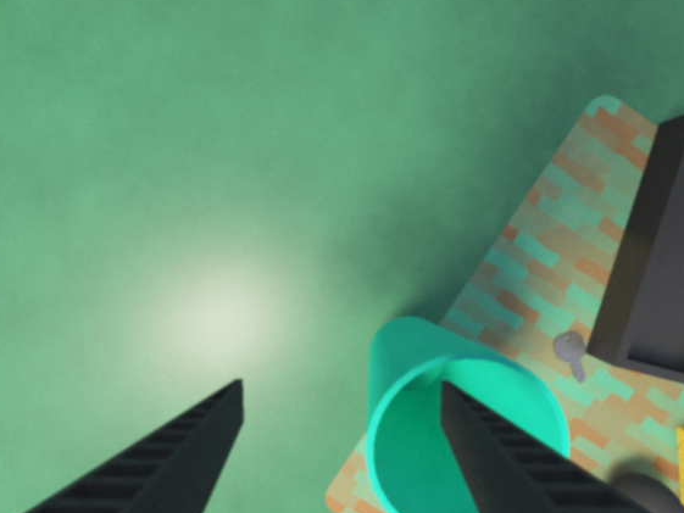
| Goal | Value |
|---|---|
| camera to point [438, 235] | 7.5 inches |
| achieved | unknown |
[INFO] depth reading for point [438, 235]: 9.6 inches
